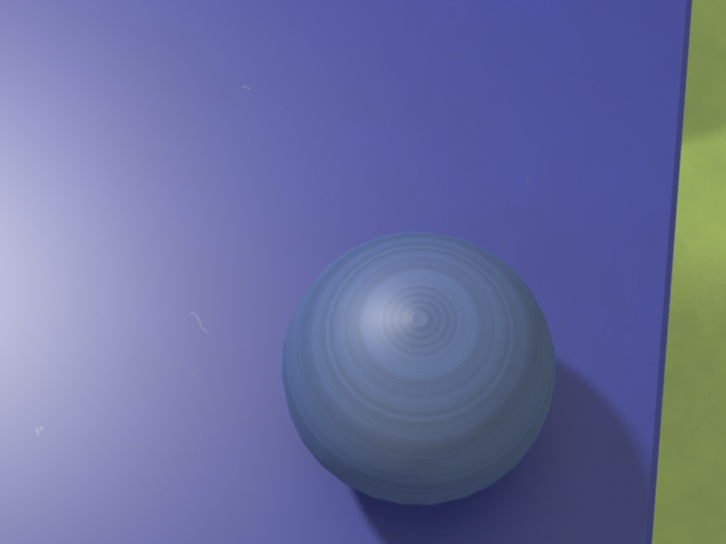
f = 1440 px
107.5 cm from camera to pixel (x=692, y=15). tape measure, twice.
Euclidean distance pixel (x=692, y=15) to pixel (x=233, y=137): 80 cm
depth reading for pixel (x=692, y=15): 107.5 cm
